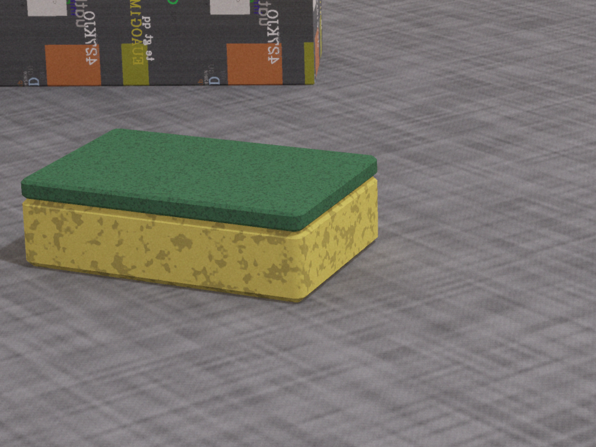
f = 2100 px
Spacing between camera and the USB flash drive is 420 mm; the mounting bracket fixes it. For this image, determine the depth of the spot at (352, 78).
869 mm
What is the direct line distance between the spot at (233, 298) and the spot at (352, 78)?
254 mm
